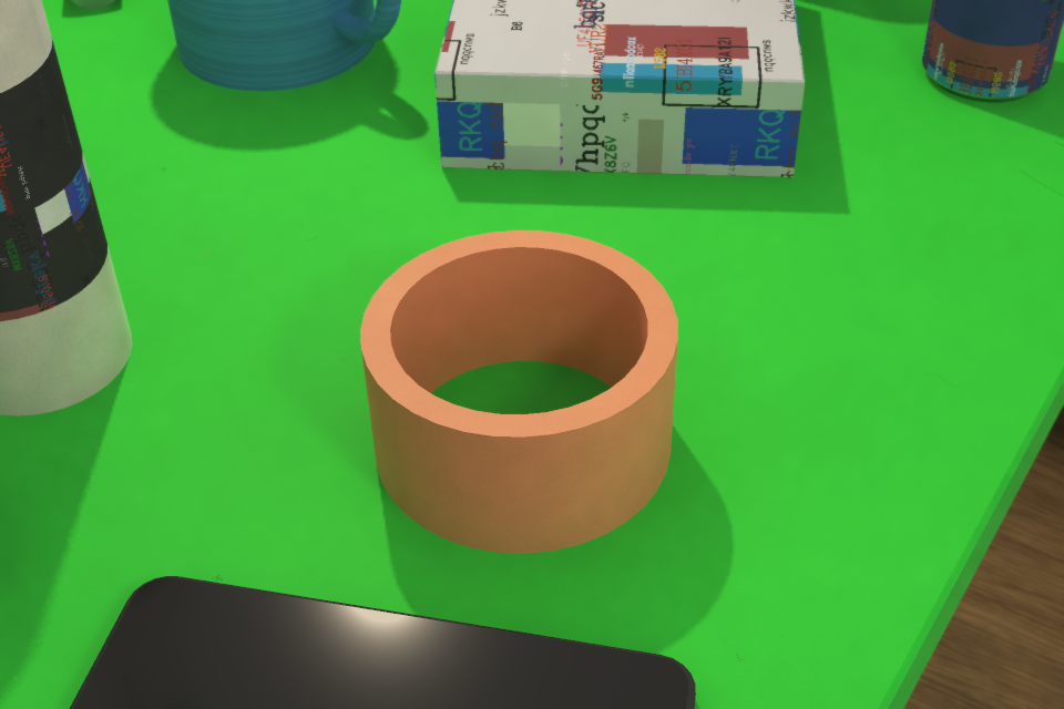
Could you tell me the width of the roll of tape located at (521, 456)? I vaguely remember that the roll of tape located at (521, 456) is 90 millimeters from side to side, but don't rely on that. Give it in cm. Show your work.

Distance ≈ 41.5 cm
Edges: (367, 392), (674, 392)
Size in the image = 674 - 367 = 307 px
Focal length ≈ 1440 px
True size = distance * size in the image / focal length = 41.5 * 307 / 1440 = 8.8 cm
